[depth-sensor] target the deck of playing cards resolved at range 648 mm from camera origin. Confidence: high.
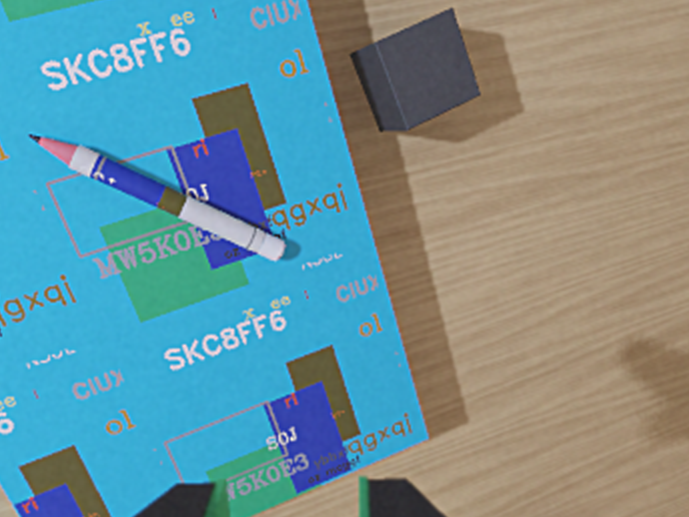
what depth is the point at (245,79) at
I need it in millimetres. 223 mm.
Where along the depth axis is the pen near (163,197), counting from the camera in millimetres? 214 mm.
